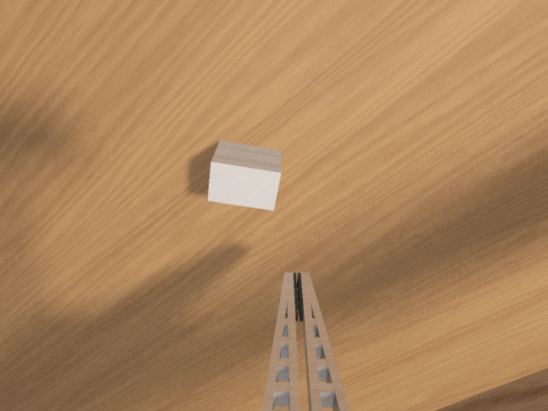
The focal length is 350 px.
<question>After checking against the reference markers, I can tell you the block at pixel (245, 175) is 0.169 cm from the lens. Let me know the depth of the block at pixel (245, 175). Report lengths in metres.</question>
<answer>Roughly 0.169 meters. The 0.169 cm figure must have the wrong number or unit.</answer>
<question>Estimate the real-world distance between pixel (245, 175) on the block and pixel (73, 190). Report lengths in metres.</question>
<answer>~0.114 meters</answer>
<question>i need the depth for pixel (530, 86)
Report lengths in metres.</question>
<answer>~0.175 meters</answer>
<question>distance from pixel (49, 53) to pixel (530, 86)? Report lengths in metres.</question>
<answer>~0.239 meters</answer>
